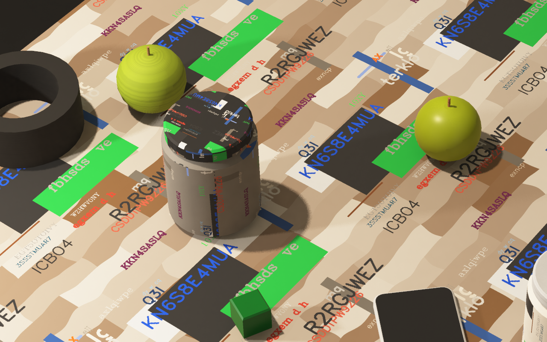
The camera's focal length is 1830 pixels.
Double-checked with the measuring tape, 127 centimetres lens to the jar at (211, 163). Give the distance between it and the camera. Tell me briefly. That's given as 127 centimetres.
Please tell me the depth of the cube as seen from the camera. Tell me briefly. Depth: 125 centimetres.
